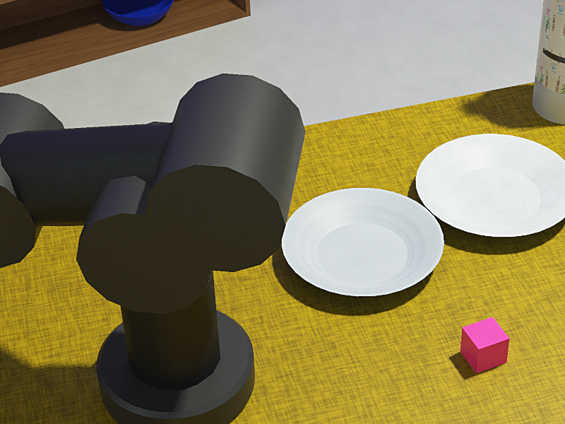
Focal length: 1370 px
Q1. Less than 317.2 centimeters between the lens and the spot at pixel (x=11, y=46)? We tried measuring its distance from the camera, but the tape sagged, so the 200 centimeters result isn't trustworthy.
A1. yes

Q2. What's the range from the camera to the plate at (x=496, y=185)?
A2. roughly 140.7 centimeters

